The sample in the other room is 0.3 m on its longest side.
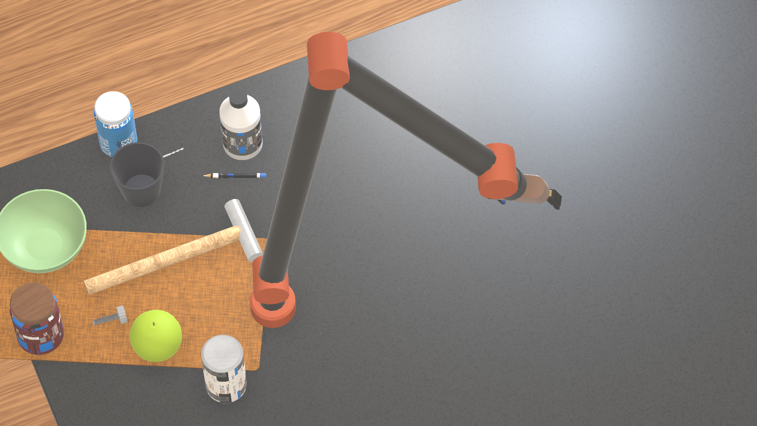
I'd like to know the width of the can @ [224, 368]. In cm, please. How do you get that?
Distance from the camera ≈ 422.3 cm
Endpoints: (203, 371), (244, 366)
Size in the image = sqrt((244 - 203)^2 + (371 - 366)^2) = 41 px
Focal length ≈ 2680 px
Actual size = distance from the camera * size in the image / focal length = 422.3 * 41 / 2680 = 6.5 cm
